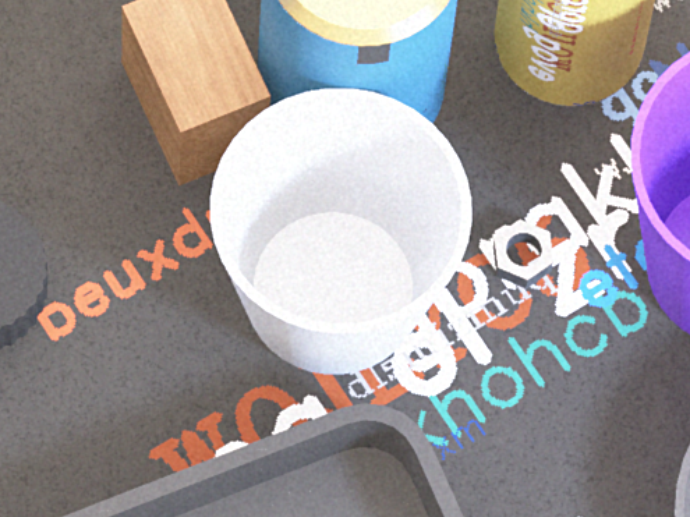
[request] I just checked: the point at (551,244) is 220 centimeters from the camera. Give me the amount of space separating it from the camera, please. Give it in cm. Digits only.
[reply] 220
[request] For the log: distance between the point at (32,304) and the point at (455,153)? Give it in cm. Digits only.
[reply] 16
